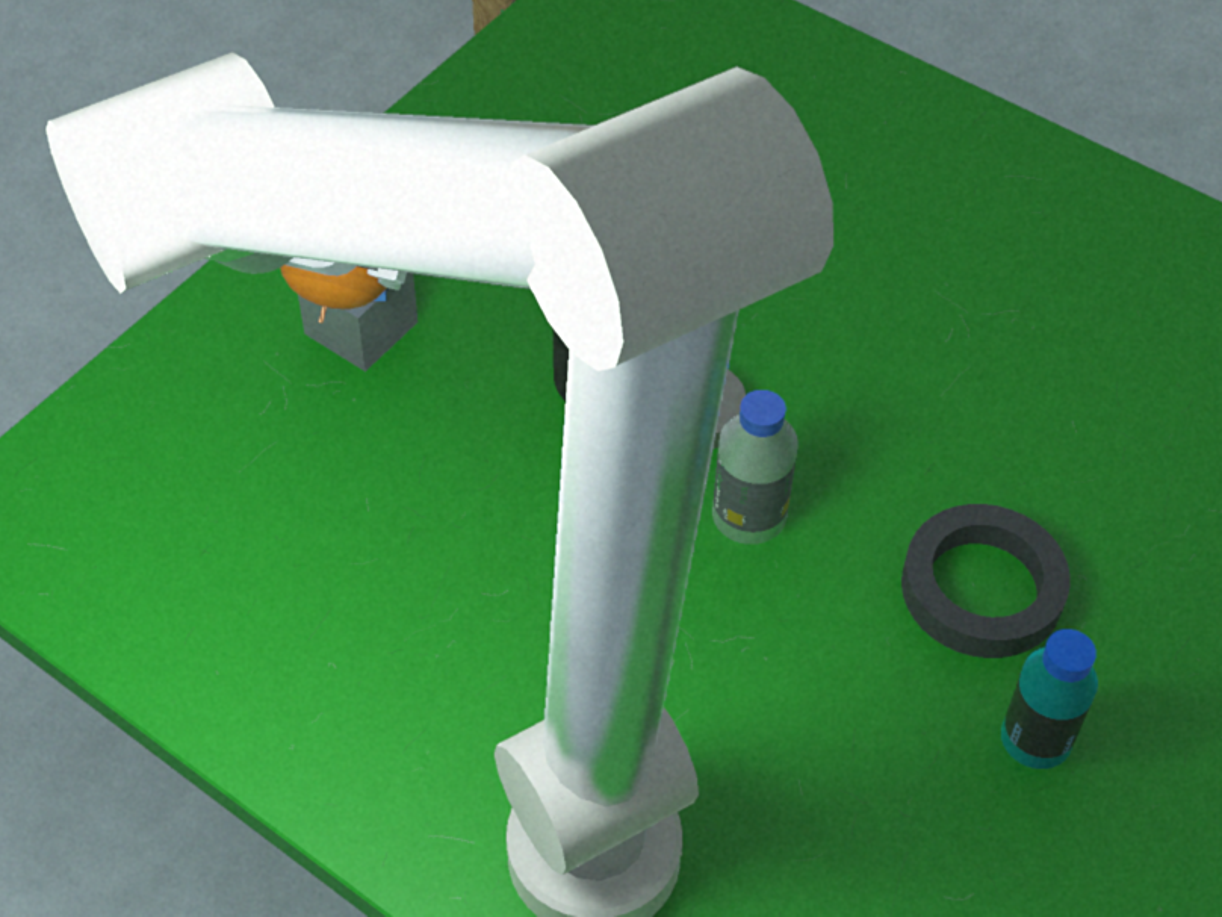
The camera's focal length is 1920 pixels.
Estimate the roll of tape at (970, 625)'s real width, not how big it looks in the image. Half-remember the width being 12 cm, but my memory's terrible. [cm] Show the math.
Depth ≈ 131.4 cm
Edge pixels: (906, 554), (1063, 607)
Apparent span = √((1063 - 906)² + (607 - 554)²) = 166 px
Real span = depth · apparent span / focal length = 131.4 · 166 / 1920 = 11.4 cm
